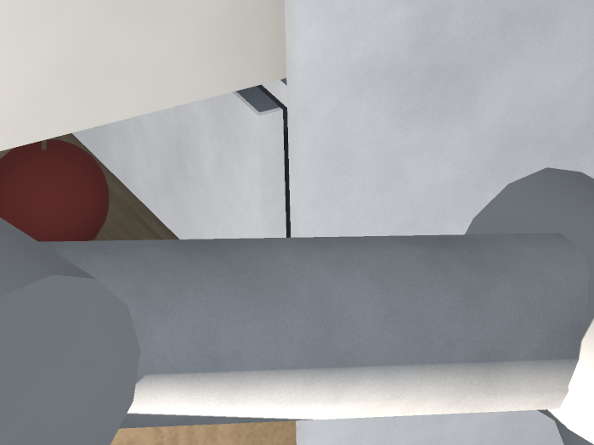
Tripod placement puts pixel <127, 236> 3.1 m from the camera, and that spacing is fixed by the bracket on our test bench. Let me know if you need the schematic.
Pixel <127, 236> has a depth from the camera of 3.1 m.
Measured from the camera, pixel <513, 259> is 1.93 m away.
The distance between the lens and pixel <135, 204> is 3.14 m.
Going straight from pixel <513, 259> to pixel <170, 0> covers 0.67 m.
